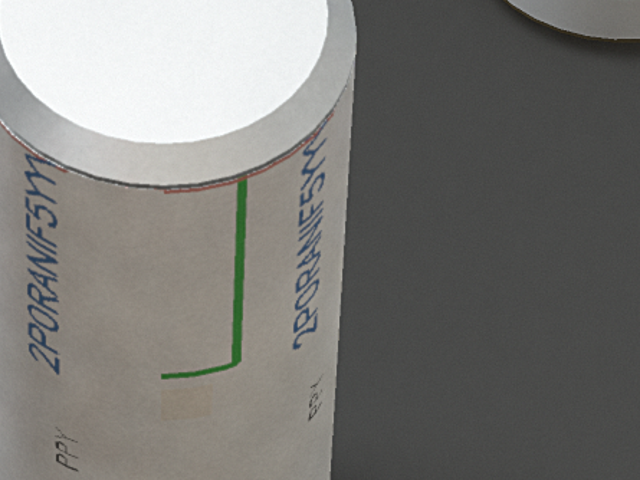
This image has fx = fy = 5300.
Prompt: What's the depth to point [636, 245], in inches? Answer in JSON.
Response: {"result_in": 34.1}

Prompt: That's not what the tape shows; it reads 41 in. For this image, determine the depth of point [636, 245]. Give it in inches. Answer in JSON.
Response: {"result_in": 41}

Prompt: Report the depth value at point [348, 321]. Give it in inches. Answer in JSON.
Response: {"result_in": 40.5}

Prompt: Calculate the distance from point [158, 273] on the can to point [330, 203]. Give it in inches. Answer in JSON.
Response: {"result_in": 1.3}

